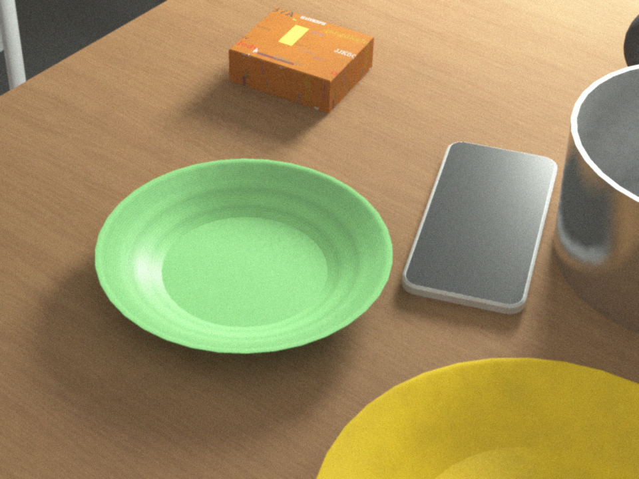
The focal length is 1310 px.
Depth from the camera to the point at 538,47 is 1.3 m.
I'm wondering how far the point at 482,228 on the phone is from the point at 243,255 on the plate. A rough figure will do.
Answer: 0.2 m
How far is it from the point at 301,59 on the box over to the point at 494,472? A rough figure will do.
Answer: 0.48 m
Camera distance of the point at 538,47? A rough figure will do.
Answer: 1.3 m
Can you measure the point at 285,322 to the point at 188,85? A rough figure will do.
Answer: 0.34 m
